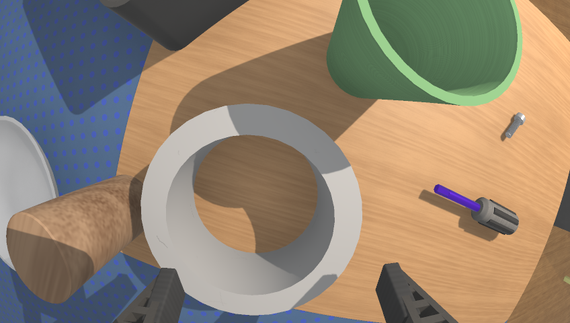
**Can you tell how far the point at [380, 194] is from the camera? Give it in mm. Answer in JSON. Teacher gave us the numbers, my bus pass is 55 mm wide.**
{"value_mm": 170}

